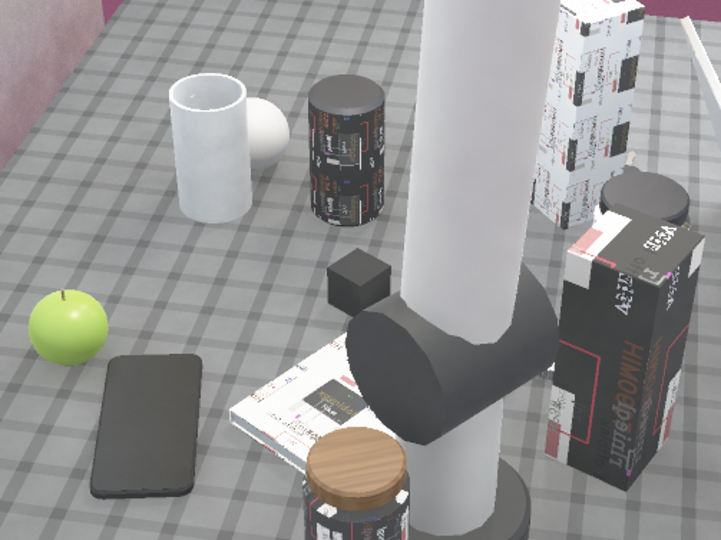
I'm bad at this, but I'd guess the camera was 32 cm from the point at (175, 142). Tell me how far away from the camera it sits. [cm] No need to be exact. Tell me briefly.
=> About 126 cm from the camera.
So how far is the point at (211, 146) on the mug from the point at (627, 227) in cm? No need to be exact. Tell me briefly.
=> roughly 42 cm
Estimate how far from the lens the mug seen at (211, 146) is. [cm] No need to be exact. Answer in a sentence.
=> The depth is 124 cm.
